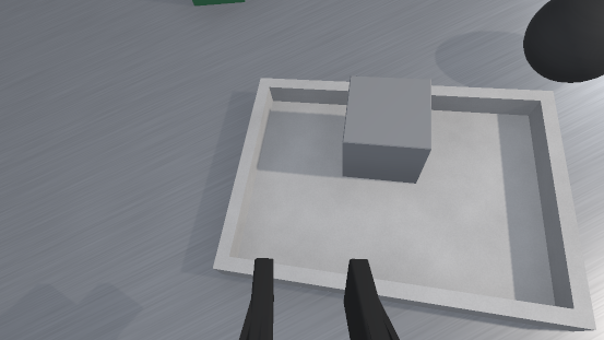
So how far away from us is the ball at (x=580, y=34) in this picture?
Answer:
0.21 m.
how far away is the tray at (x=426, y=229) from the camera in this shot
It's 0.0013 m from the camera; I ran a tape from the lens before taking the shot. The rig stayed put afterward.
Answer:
Roughly 0.216 m. The 0.0013 m figure must have the wrong number or unit.
